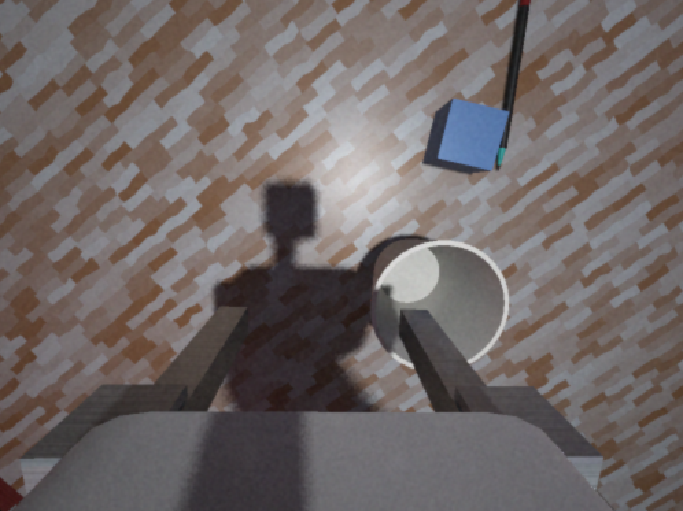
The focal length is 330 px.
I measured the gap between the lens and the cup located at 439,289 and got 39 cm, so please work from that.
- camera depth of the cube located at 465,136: 32 cm
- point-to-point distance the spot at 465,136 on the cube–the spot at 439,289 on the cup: 17 cm
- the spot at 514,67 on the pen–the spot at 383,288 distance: 28 cm
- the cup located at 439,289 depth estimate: 39 cm
